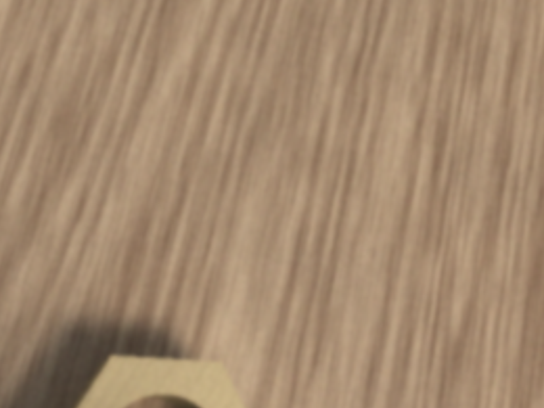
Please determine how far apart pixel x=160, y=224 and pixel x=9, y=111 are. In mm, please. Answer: 36 millimetres
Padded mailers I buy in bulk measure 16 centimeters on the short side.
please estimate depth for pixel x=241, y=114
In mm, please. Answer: 178 millimetres
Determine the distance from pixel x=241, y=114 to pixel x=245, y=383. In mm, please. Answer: 54 millimetres
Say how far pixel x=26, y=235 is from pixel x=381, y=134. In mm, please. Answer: 76 millimetres
